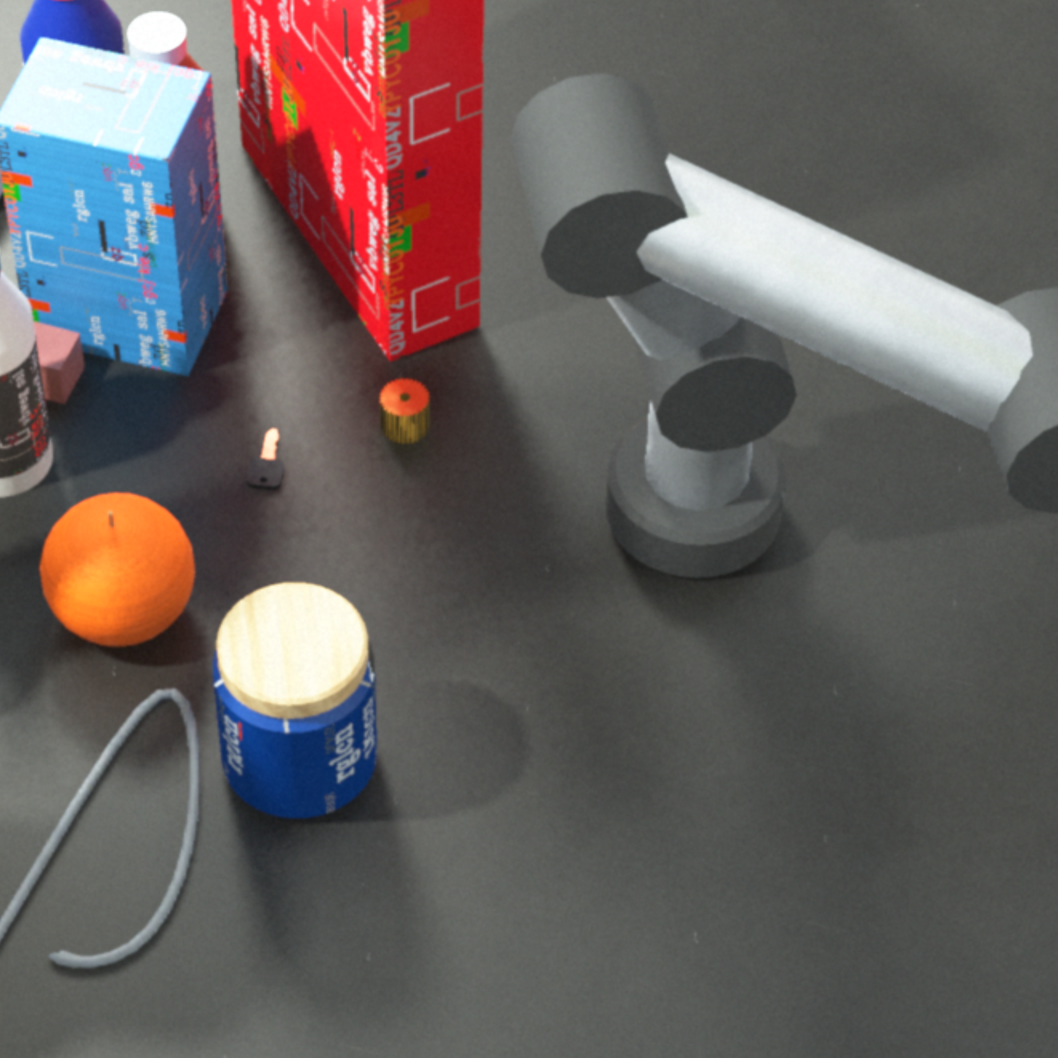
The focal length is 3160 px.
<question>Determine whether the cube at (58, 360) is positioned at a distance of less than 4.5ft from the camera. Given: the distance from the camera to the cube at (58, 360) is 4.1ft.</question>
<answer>yes</answer>
